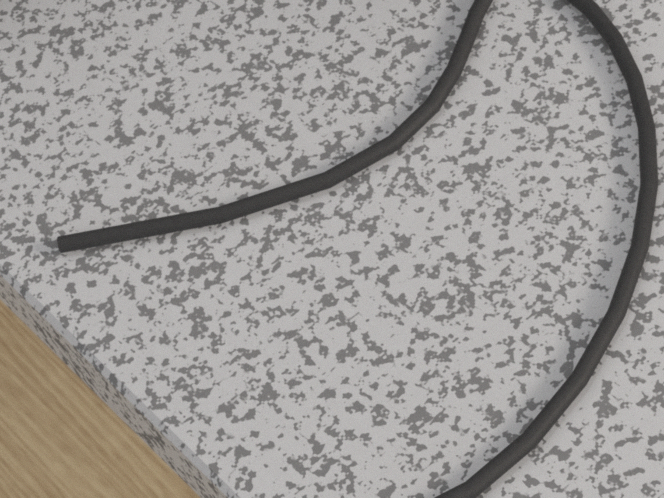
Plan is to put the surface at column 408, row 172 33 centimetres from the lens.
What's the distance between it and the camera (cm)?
70
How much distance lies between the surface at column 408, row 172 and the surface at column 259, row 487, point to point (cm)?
11
